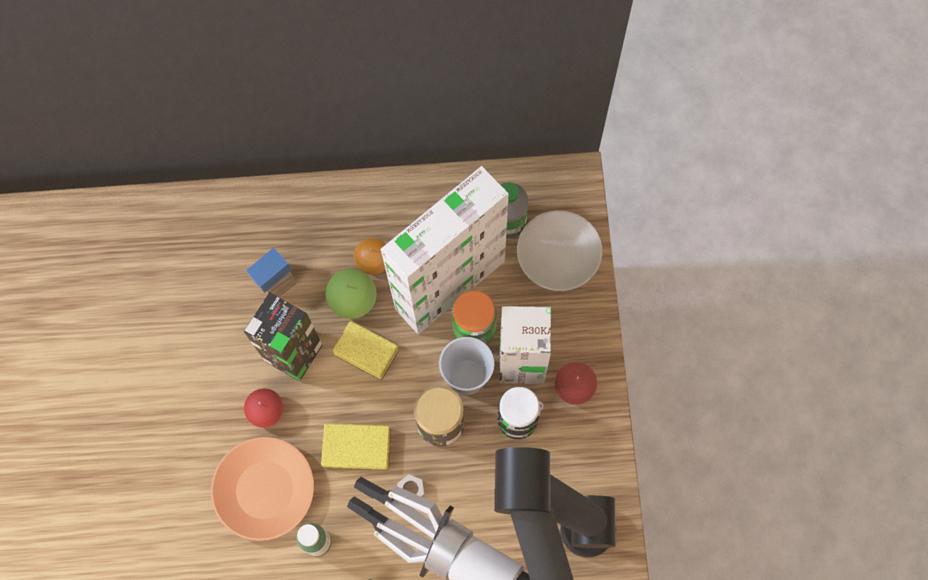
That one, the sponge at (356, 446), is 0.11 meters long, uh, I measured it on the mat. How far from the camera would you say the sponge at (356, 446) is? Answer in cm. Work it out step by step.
Real size = 11.0 cm, as given
Opposite edges: (322, 445), (389, 448)
Size in the image = √((389 − 322)² + (448 − 445)²) = 67 px
Focal length ≈ 1200 px
Depth = focal length × real size ÷ size in the image = 1200 × 11.0 ÷ 67 = 197.0 cm
